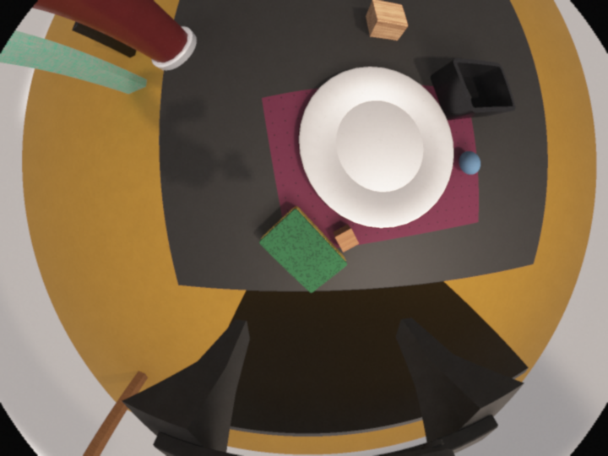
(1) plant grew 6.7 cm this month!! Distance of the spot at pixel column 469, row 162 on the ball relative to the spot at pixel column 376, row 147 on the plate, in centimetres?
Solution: Straight line: 16 cm.
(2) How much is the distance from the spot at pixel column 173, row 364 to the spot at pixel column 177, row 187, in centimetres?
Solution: The distance is about 235.3 cm.
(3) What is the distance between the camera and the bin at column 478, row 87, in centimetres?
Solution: 25.4 cm from the camera.
